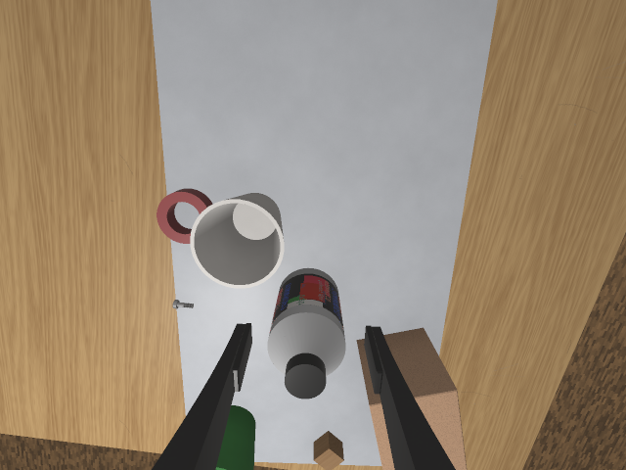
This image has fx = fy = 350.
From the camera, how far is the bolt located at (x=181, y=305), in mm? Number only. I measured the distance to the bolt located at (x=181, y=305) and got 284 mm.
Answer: 284
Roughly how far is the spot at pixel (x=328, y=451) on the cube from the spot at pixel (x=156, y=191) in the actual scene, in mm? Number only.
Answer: 262
